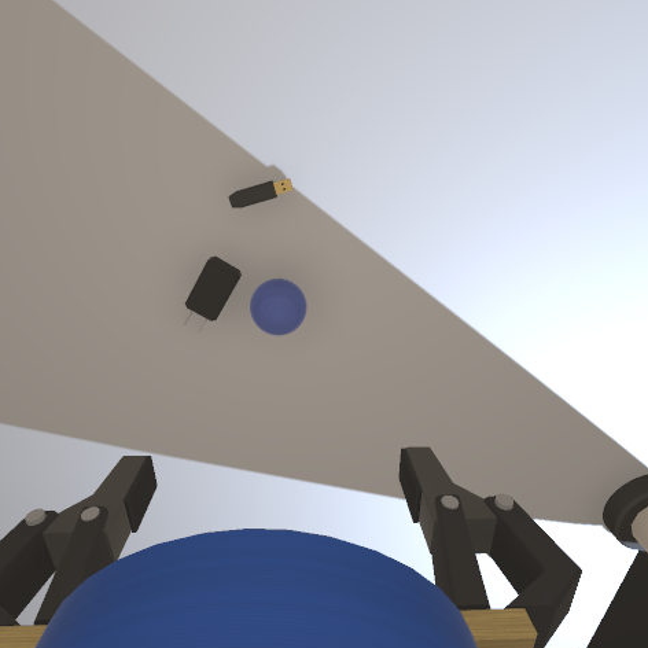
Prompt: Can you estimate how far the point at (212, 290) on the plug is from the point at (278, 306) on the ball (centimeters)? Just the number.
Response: 5.5

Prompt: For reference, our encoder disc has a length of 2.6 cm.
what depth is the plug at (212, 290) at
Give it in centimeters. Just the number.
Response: 29.9

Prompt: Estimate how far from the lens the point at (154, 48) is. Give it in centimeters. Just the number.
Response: 25.8

